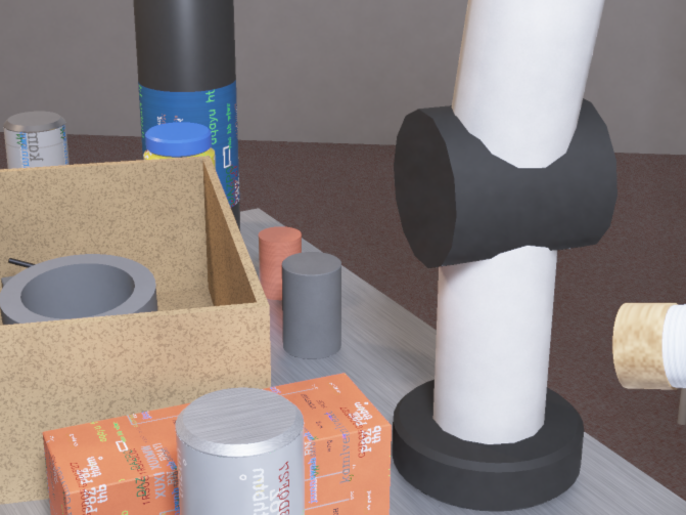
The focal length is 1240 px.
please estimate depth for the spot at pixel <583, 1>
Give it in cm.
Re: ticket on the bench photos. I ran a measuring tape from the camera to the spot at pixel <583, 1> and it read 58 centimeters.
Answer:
58 centimeters.
